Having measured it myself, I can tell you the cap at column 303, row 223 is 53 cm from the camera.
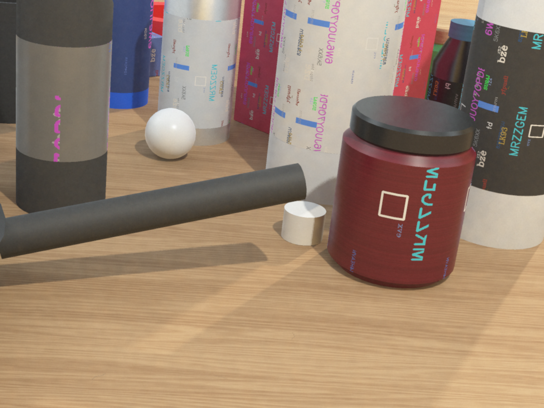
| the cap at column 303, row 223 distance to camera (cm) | 53 |
